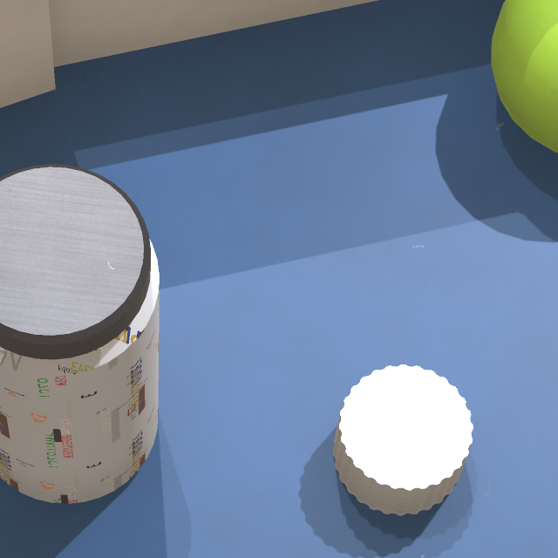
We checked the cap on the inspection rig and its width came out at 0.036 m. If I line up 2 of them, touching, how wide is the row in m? 0.072 metres.
